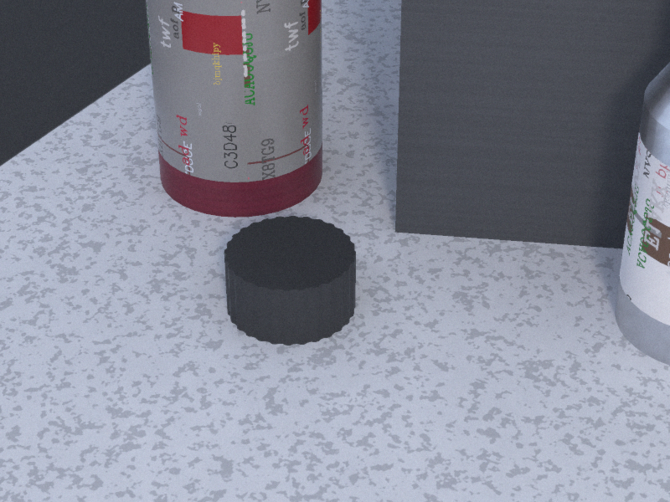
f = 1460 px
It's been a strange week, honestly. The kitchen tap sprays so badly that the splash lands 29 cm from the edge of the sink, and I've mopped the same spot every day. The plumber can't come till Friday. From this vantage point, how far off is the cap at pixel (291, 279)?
About 46 cm

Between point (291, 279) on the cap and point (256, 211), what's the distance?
About 7.4 cm

